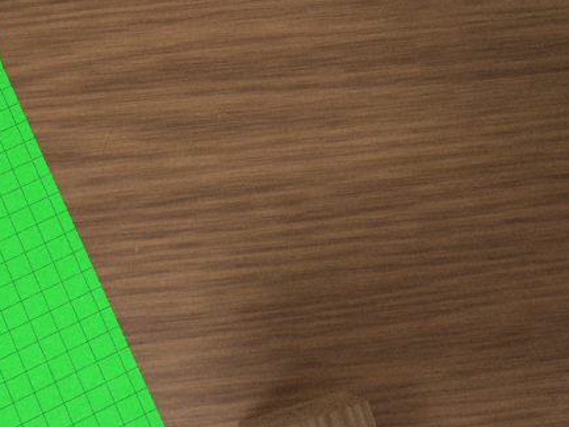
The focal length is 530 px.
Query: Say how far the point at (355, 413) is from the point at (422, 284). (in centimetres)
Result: 6.6 centimetres.
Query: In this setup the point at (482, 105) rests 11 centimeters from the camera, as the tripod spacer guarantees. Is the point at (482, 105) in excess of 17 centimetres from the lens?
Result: No.
